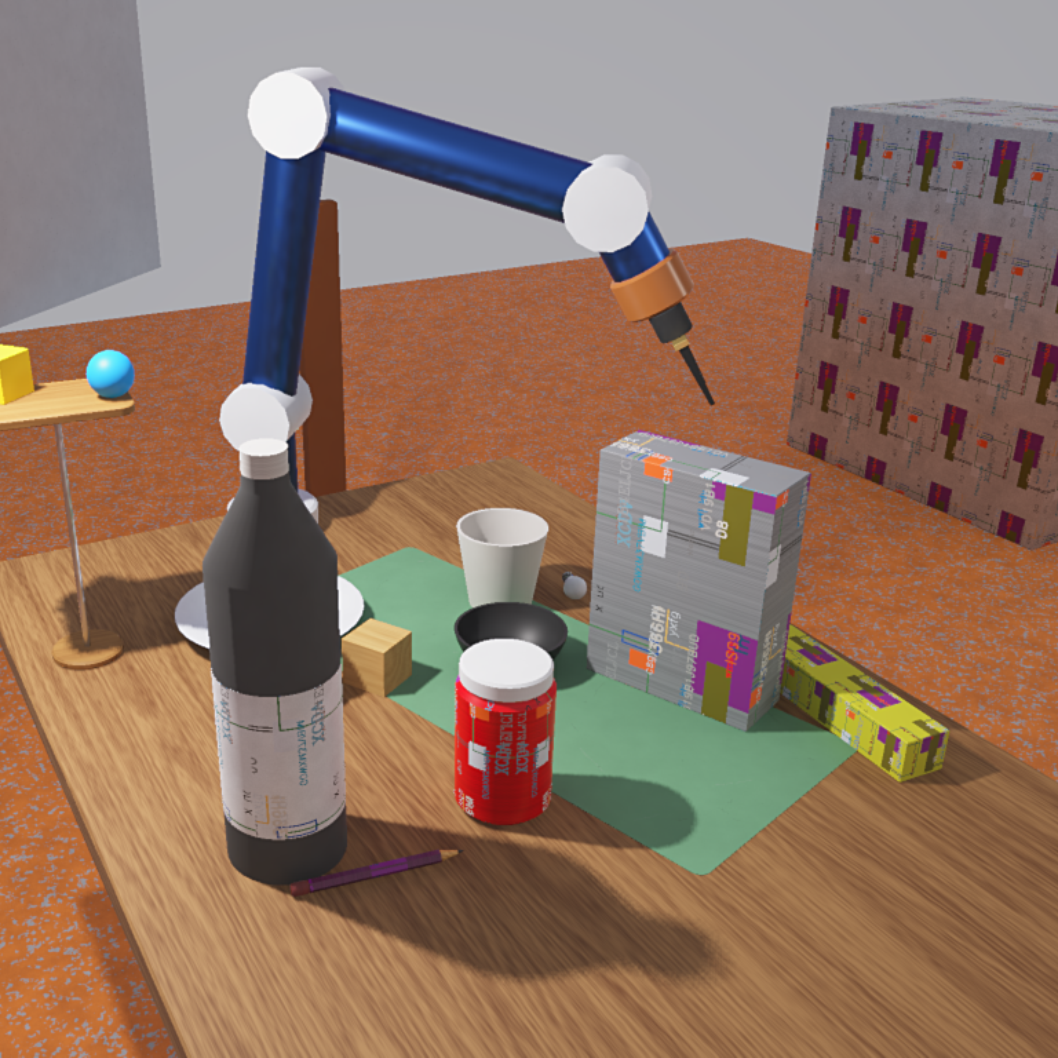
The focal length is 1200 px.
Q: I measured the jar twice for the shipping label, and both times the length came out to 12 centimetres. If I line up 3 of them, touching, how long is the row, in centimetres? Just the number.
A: 36
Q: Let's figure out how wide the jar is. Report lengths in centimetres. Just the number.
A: 6
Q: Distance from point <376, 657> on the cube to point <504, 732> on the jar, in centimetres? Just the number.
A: 19
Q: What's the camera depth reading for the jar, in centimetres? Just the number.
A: 76
